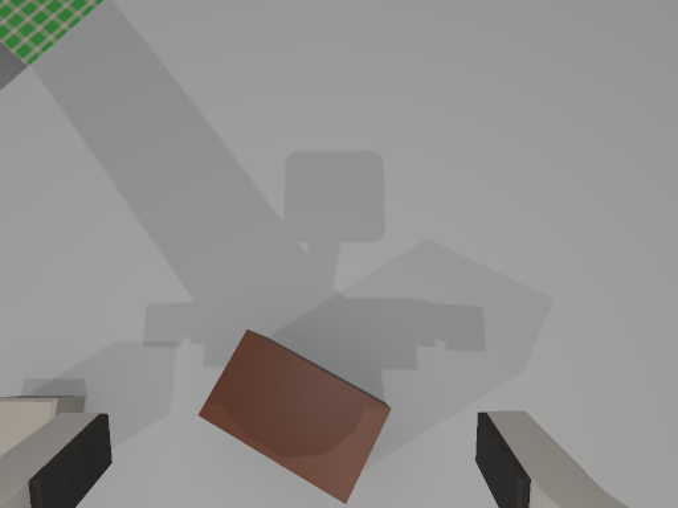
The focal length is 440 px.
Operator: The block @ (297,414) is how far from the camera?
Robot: 6.6 inches.
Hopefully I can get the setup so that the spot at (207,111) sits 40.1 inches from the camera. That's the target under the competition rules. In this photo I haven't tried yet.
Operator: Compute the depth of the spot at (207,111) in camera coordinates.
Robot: 9.8 inches.
